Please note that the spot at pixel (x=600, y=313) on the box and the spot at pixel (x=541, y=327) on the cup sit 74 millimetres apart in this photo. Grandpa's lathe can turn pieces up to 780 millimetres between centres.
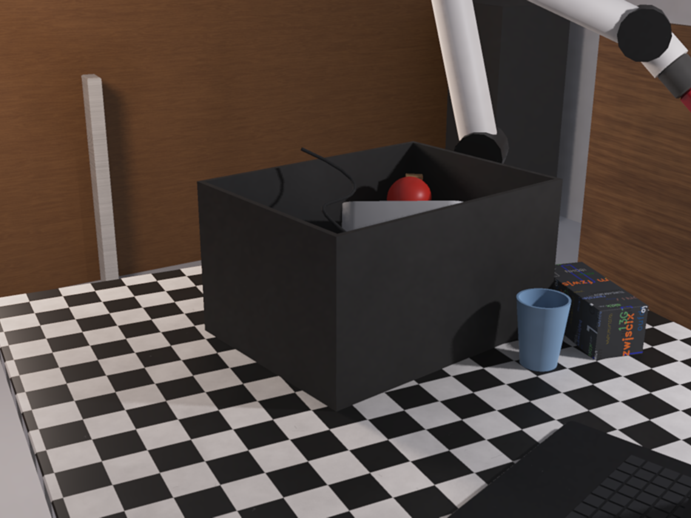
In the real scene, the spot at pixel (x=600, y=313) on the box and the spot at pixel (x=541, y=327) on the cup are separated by 74 millimetres, point to point.
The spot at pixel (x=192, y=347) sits 972 millimetres from the camera.
